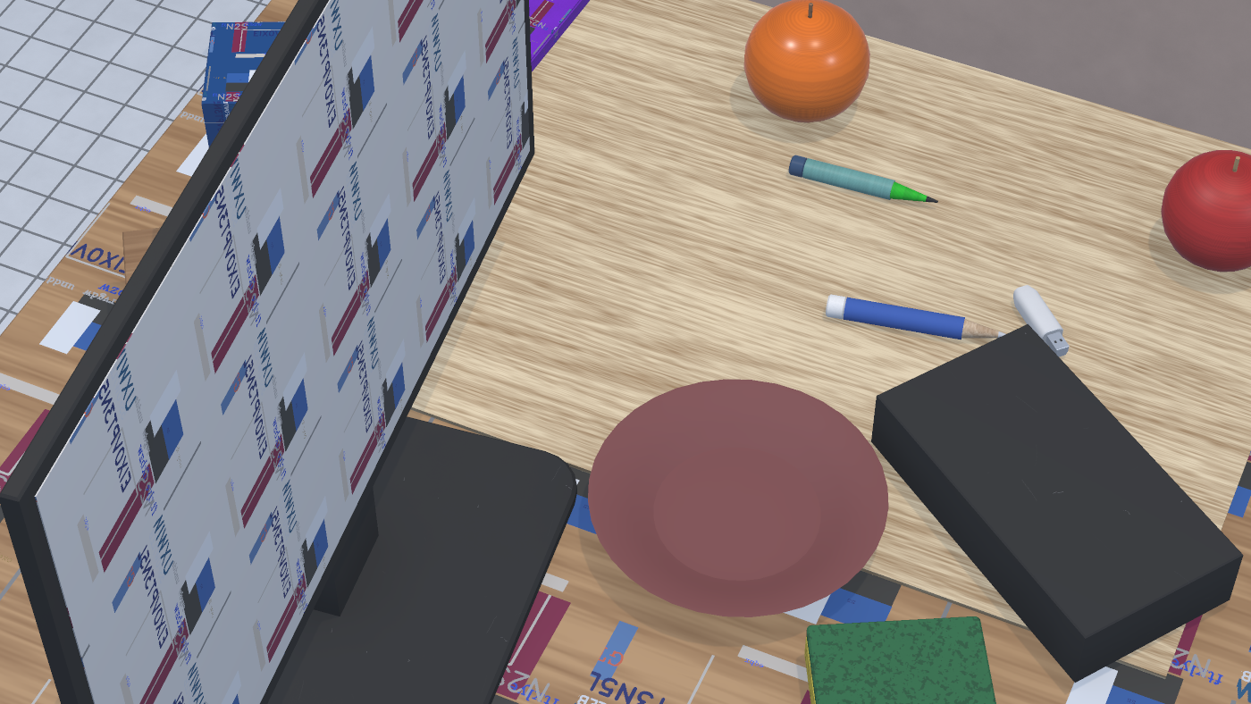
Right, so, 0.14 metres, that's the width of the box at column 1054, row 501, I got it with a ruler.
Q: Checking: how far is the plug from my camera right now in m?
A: 1.87 metres
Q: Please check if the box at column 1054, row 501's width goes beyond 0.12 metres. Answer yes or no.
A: Yes
